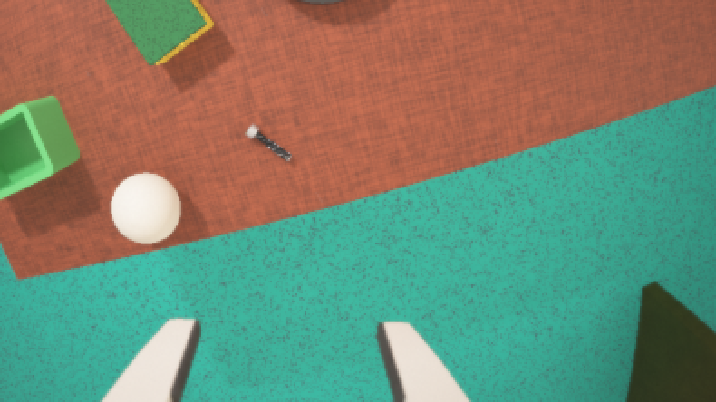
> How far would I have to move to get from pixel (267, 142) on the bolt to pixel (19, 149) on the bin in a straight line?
9.9 in
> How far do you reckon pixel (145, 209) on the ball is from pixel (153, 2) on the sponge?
6.5 in
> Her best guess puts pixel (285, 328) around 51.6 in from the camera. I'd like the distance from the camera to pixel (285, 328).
49.9 in
